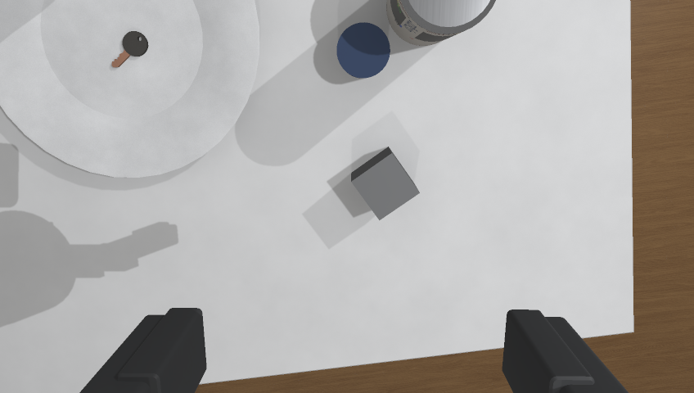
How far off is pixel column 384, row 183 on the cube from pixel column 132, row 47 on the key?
0.252 metres
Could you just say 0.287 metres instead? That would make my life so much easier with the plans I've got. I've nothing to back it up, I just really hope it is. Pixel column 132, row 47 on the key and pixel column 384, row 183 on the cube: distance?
0.252 metres
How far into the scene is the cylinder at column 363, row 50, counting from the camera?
0.4 metres
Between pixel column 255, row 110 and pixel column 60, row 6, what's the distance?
0.189 metres
